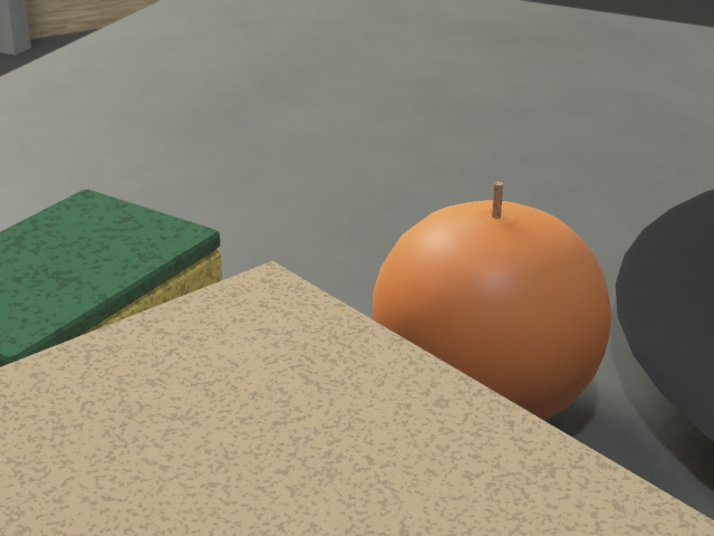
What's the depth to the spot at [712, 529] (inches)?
10.6 inches

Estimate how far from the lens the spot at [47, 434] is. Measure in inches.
11.7 inches

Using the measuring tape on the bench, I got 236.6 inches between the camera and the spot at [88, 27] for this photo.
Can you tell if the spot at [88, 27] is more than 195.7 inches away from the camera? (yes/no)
yes

